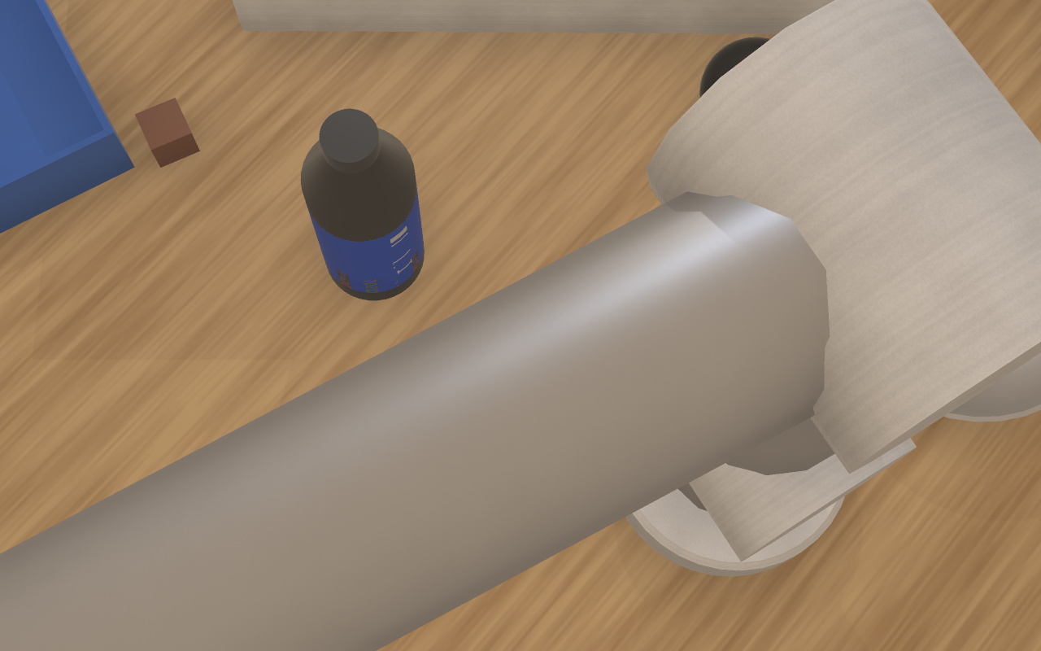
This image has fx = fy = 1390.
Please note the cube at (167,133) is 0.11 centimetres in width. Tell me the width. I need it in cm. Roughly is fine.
That 0.11 centimetres doesn't fit this picture. I'd estimate 3 centimetres.
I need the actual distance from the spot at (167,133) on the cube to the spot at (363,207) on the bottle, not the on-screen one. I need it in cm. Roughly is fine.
19 centimetres
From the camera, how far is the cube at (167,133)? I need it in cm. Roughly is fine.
86 centimetres
